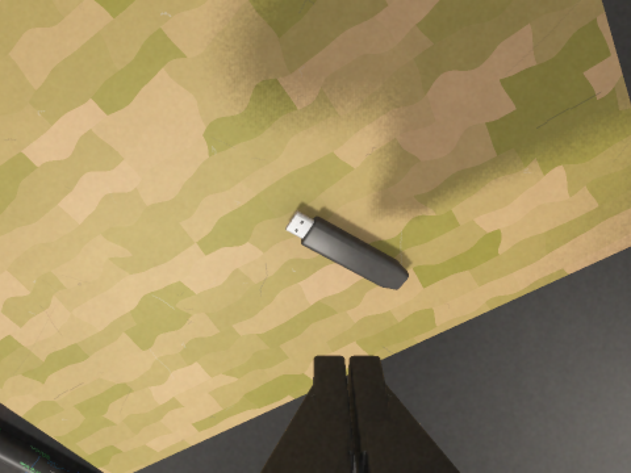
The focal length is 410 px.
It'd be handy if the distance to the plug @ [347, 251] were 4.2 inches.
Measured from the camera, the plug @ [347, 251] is 5.6 inches away.
